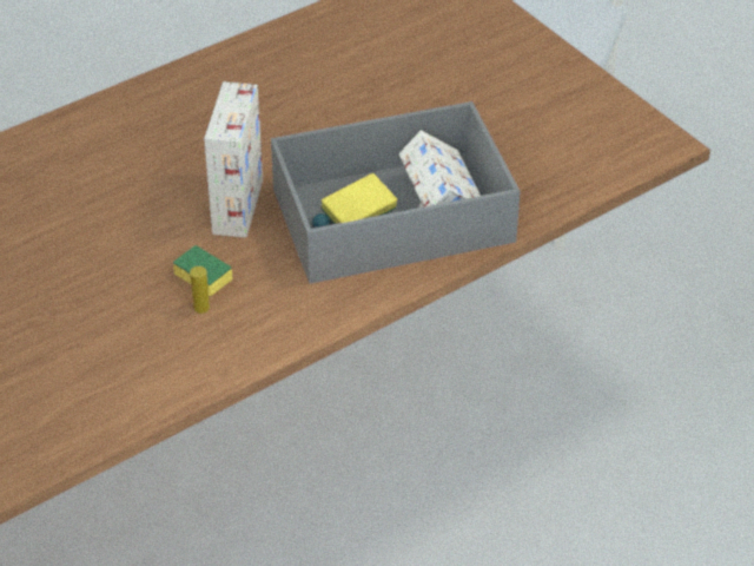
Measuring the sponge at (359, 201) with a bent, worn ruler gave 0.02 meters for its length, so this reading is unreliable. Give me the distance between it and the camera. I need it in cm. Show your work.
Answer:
True span ≈ 11.8 cm
Opposite edges: (330, 218), (387, 189)
Apparent span = √((387 − 330)² + (218 − 189)²) = 64 px
Focal length ≈ 1780 px
Distance = focal length × true span / apparent span = 1780 × 11.8 / 64 = 328.2 cm
